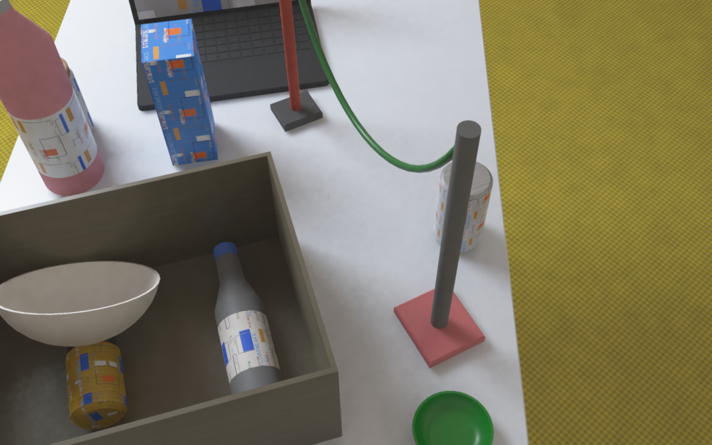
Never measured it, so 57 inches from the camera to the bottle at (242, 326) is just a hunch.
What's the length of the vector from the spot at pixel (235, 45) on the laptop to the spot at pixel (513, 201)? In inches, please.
~37 inches
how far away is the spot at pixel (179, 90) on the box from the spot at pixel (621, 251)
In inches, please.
~48 inches
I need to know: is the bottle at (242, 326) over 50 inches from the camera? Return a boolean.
false
